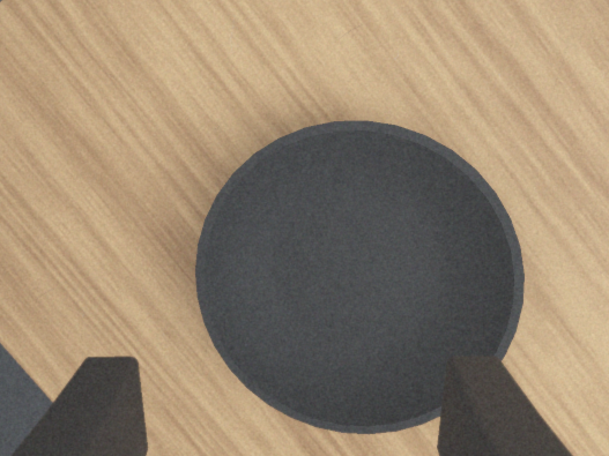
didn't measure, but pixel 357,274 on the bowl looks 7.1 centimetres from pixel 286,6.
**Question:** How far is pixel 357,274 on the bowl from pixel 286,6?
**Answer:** 9.2 centimetres.

